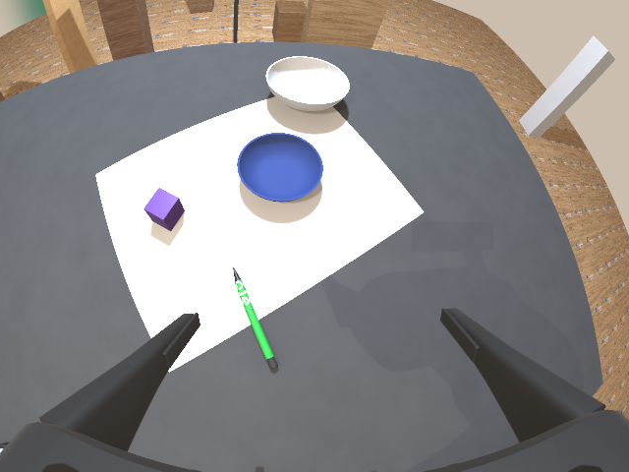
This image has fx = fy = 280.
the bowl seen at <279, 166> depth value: 15.3 inches
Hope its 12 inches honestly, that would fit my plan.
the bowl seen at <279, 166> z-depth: 15.3 inches
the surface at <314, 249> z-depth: 13.9 inches
